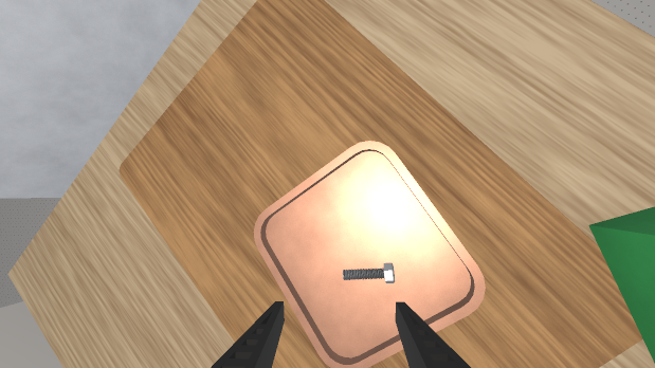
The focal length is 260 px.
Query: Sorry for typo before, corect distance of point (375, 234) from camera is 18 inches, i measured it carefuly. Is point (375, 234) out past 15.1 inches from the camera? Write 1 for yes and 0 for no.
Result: 1
